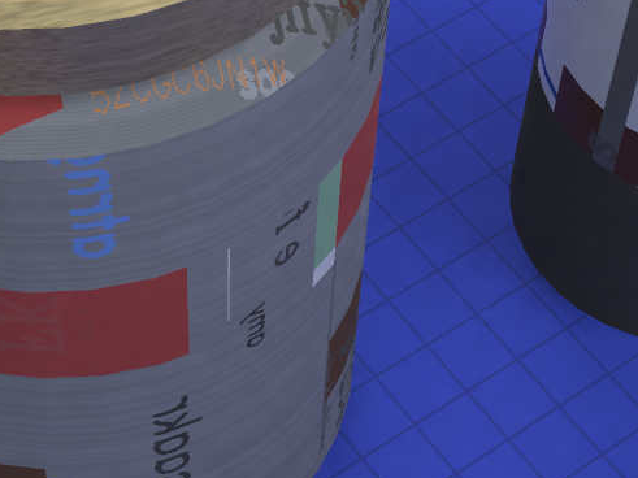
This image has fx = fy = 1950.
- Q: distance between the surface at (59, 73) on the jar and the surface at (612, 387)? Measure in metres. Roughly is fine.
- Somewhere around 0.16 m.
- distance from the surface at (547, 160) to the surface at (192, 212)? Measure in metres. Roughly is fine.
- I get 0.11 m.
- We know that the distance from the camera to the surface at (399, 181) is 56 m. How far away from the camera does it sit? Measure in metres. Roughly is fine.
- It looks closer to 0.36 m, so I'd double-check that 56 m.
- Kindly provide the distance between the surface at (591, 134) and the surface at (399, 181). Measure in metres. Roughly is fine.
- Around 0.06 m.
